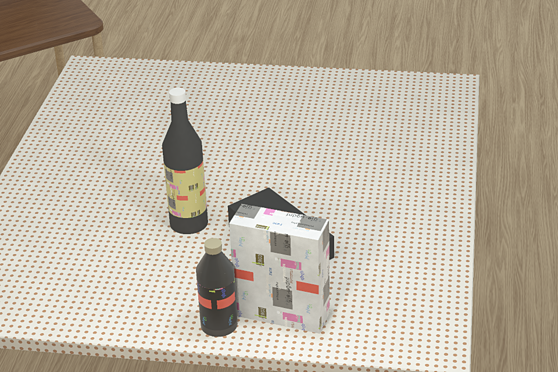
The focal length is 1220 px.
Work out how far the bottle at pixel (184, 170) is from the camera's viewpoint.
~2.31 meters.
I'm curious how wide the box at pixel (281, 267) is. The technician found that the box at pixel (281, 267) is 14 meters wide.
About 0.16 meters, going by the photo. Is 14 meters a typo?
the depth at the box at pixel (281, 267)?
~2.09 meters.
